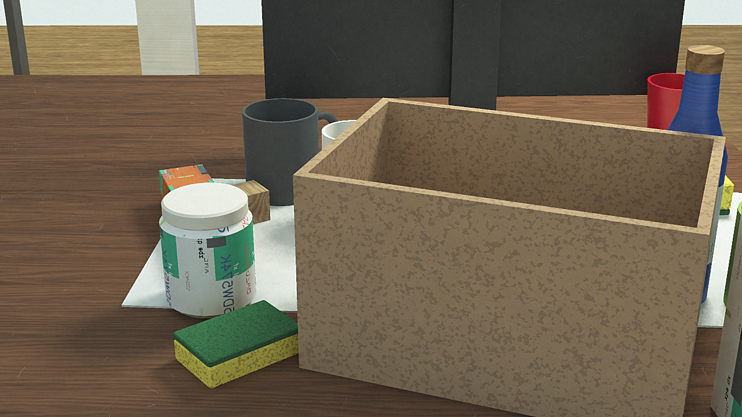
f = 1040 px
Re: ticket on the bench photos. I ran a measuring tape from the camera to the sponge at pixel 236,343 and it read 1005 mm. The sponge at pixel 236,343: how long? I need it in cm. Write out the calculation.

Depth = 100.5 cm (given)
Opposite edges: (182, 364), (296, 322)
Size in the image = √((296 − 182)² + (364 − 322)²) = 121 px
True size = depth × size in the image ÷ focal length = 100.5 × 121 ÷ 1040 = 11.7 cm
